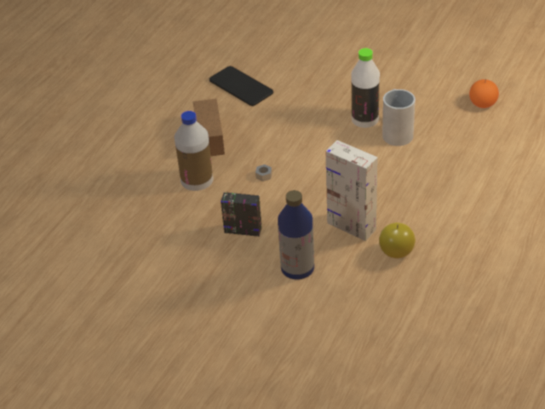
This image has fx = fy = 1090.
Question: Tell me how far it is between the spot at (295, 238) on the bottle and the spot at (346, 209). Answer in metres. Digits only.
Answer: 0.16

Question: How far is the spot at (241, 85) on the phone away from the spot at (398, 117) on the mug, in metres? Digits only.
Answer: 0.42

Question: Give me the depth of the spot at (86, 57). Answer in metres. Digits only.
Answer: 2.64

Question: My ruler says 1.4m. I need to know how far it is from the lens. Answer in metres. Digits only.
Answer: 1.4

